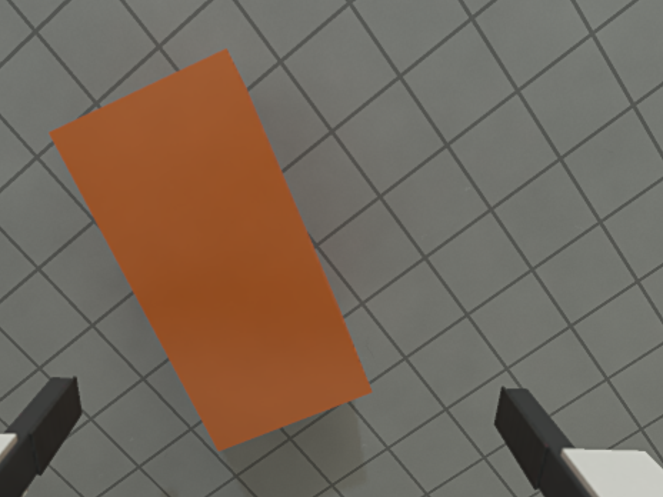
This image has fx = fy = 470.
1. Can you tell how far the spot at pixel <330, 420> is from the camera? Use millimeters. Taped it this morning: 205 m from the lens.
About 205 millimeters, going by the photo. Is 205 m a typo?
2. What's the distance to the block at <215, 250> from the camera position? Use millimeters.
It's 115 millimeters away.
